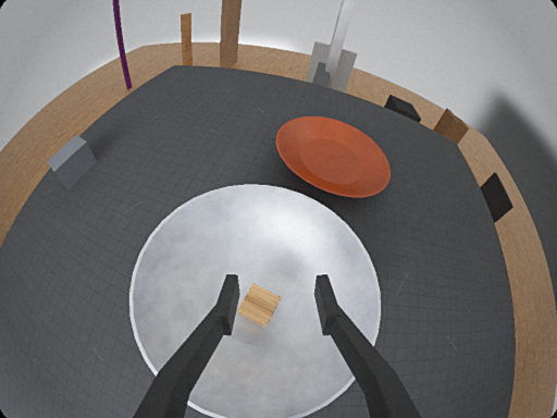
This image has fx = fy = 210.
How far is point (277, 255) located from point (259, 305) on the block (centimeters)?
Close to 6.2 cm.
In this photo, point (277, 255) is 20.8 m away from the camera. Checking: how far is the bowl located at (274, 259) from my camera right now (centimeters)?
20.6 cm.
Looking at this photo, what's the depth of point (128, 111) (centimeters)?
33.6 cm.
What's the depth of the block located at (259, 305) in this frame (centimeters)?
Roughly 15.5 cm.
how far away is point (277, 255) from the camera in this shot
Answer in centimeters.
I think there's been a mix-up: it looks like 20.8 cm, not 20.8 m.
